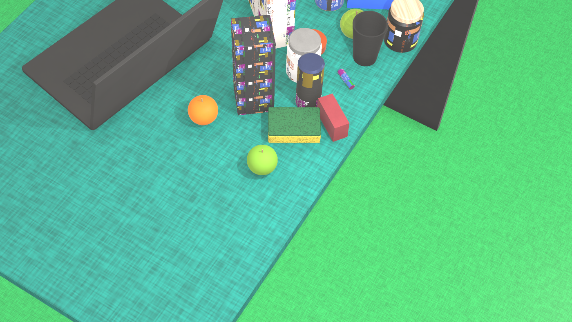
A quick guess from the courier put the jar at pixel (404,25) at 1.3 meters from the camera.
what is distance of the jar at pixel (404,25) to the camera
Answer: 1.77 meters
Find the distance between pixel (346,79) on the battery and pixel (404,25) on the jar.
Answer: 0.17 meters
